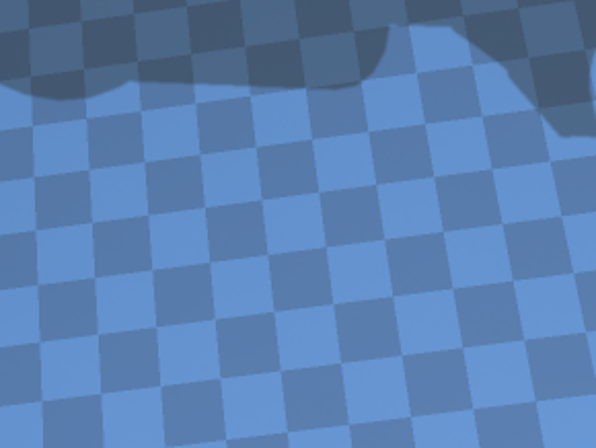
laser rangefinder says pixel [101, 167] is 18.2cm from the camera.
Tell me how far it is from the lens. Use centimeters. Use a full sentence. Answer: The depth of pixel [101, 167] is 18.2cm.
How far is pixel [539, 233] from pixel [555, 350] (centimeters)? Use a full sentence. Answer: Going straight from pixel [539, 233] to pixel [555, 350] covers 2cm.
